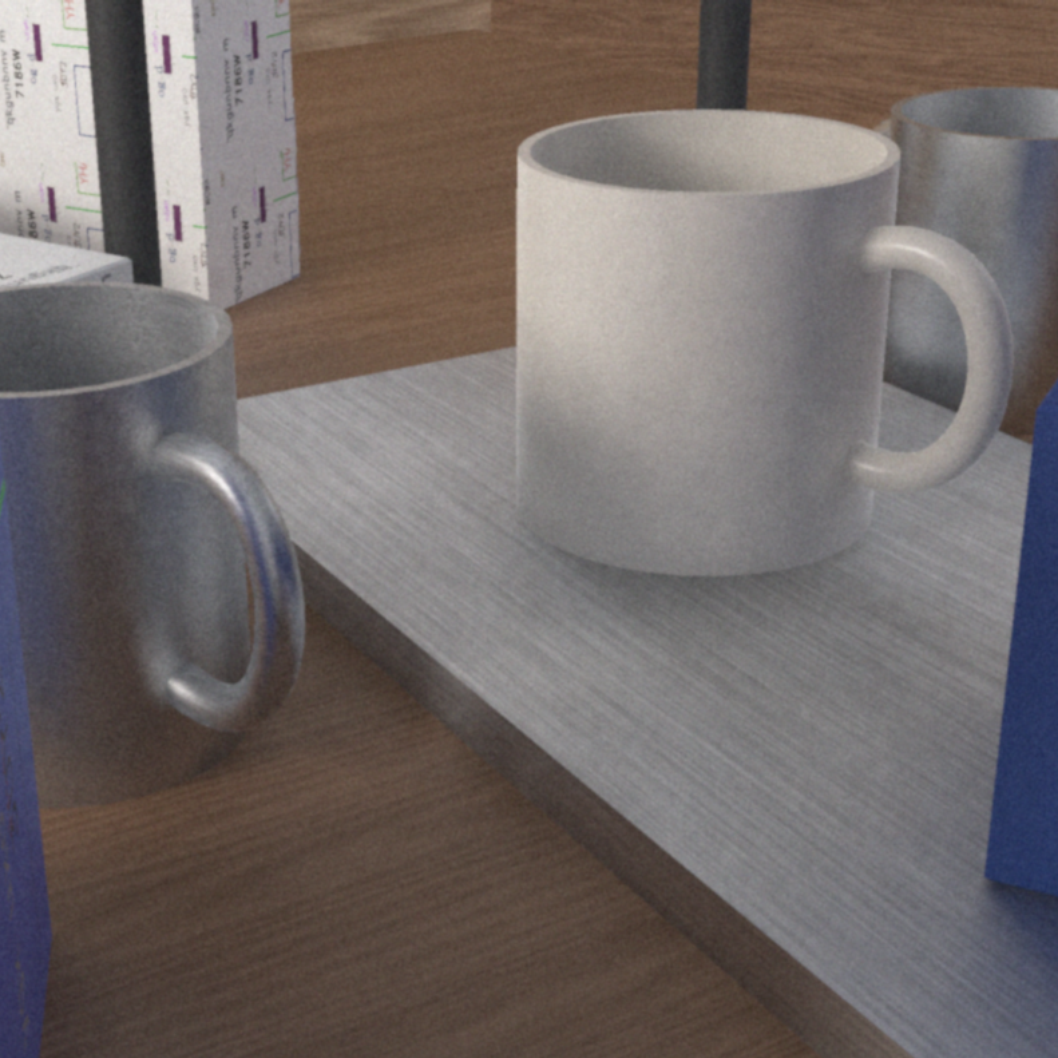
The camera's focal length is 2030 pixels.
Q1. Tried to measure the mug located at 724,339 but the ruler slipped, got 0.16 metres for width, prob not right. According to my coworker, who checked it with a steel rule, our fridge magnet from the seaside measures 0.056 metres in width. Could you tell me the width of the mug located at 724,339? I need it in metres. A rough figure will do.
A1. 0.12 metres

